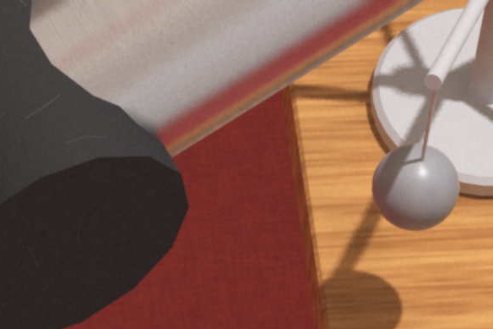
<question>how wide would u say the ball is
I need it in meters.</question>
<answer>0.04</answer>
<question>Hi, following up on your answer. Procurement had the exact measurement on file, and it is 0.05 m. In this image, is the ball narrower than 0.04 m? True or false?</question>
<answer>False</answer>
